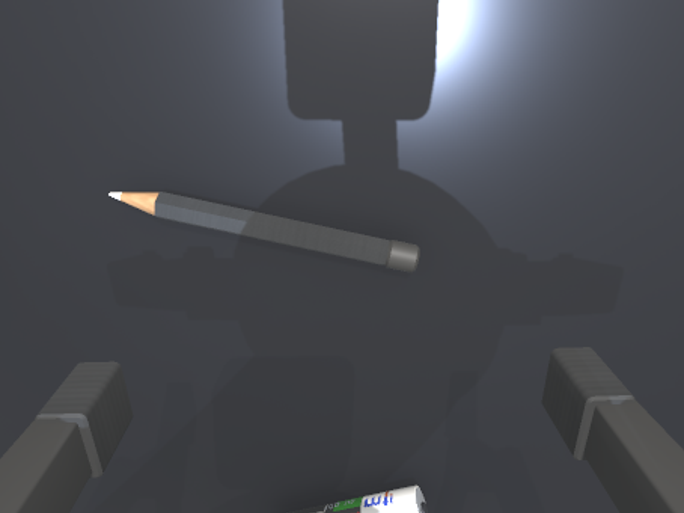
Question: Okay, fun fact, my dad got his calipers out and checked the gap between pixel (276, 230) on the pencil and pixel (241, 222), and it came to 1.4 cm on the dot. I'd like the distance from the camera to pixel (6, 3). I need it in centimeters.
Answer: Depth: 17.3 cm.

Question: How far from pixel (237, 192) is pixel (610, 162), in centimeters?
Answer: Straight line: 14.5 cm.

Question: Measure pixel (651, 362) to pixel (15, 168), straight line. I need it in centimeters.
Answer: I get 28.7 cm.

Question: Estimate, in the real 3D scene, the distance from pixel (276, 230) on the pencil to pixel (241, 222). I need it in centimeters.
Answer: Straight line: 1.4 cm.

